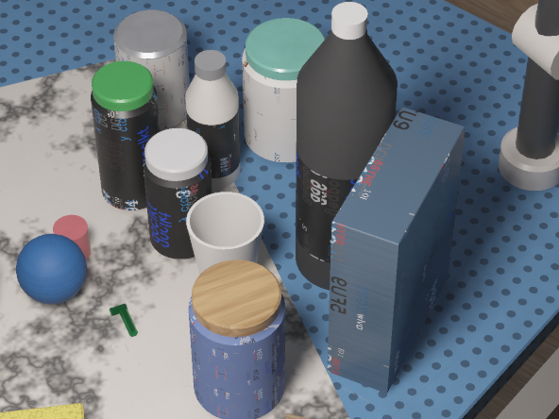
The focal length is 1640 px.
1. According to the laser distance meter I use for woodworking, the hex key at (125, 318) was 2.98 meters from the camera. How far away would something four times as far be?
11.92 meters
